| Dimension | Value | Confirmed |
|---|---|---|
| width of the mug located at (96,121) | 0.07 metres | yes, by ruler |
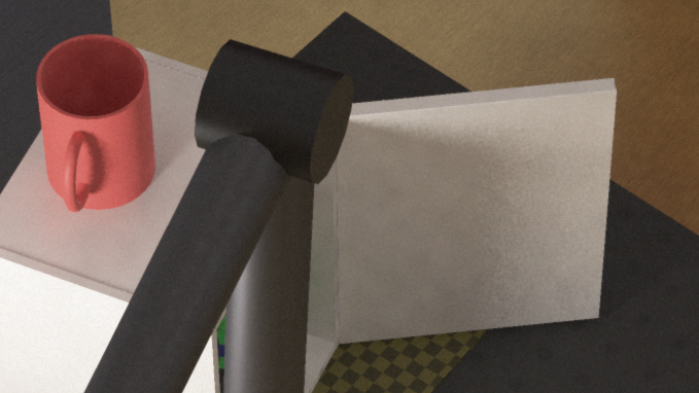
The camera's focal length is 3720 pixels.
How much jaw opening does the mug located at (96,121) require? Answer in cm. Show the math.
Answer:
True size ≈ 7.0 cm (as stated)
No estimate is needed, so the answer is 7.0 cm.
